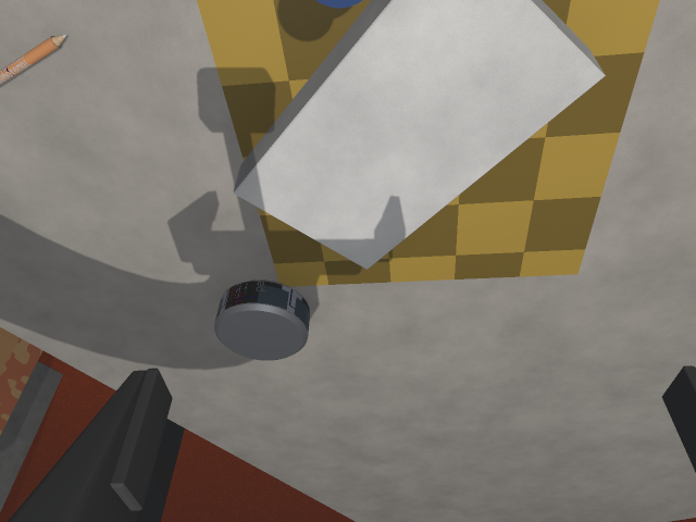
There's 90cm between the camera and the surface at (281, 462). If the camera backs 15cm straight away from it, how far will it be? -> 105cm
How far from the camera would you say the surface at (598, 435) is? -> about 79.3cm
